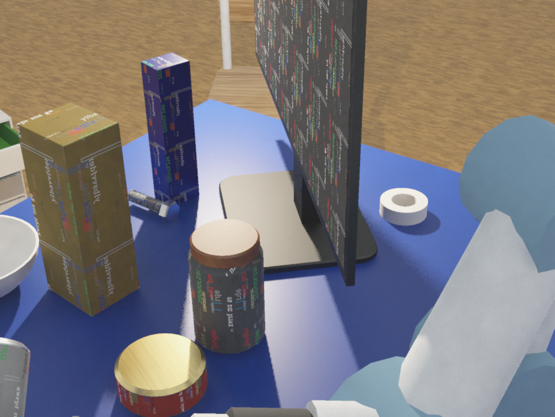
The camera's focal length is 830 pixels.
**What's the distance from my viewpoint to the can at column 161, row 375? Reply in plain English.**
It's 0.755m away.

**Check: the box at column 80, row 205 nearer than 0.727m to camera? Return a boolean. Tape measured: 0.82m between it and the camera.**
False

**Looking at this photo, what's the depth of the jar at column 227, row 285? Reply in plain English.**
0.782m from the camera.

